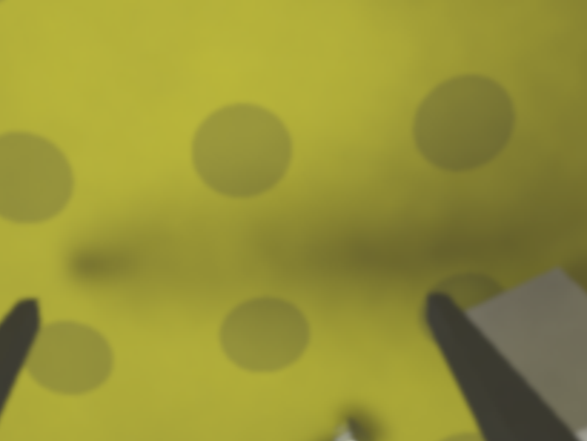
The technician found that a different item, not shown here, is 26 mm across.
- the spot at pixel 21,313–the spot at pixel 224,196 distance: 58 mm
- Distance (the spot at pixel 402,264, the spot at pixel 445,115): 46 mm
